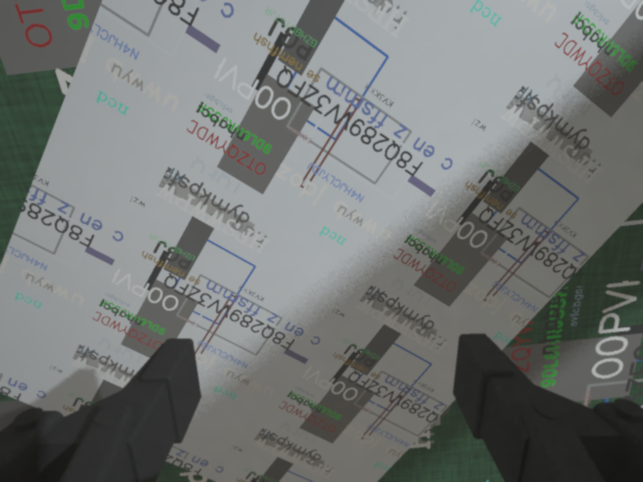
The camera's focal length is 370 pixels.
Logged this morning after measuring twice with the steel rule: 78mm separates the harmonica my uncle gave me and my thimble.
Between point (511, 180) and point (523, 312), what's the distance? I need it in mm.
63
